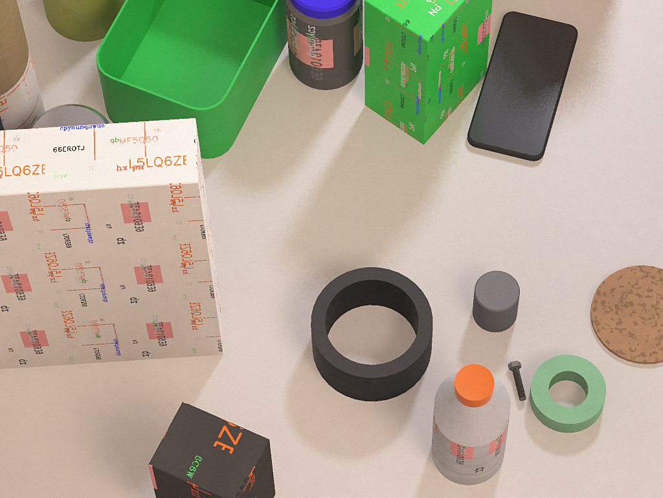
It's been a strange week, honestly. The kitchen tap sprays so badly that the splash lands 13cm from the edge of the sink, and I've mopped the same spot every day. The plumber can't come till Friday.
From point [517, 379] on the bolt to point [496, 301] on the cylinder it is 7cm.
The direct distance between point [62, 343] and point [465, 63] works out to 42cm.
